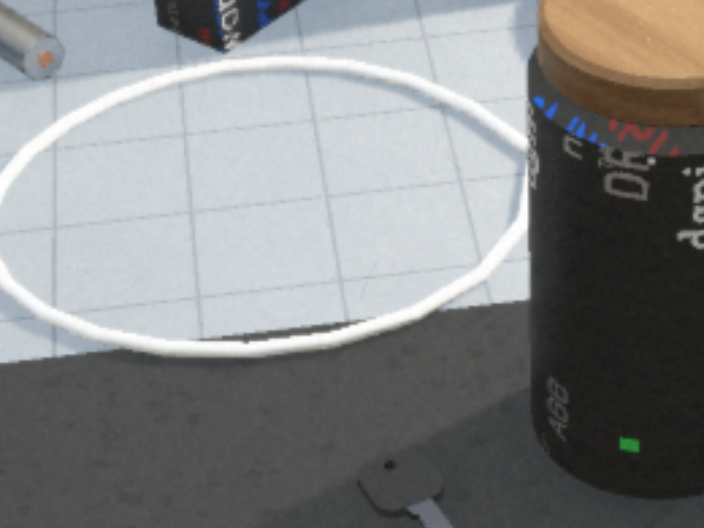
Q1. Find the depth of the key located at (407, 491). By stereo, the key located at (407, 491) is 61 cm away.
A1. 61 cm

